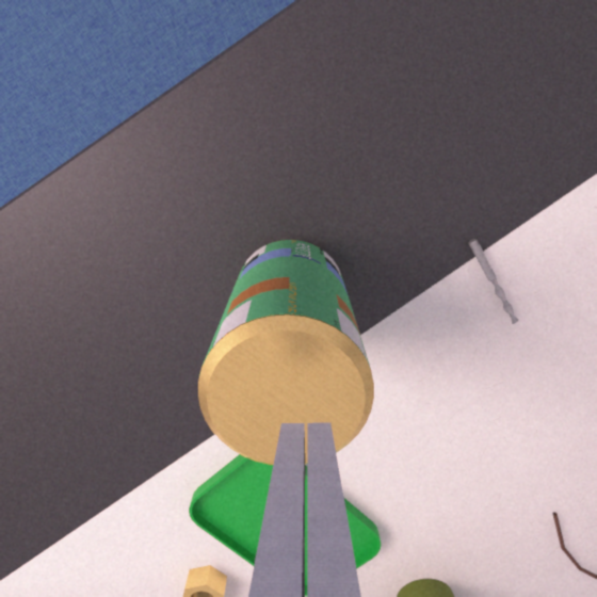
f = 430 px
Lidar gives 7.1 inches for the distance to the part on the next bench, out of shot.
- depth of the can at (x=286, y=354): 6 inches
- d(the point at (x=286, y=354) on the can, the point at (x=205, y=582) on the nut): 11.5 inches
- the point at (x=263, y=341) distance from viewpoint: 5.9 inches
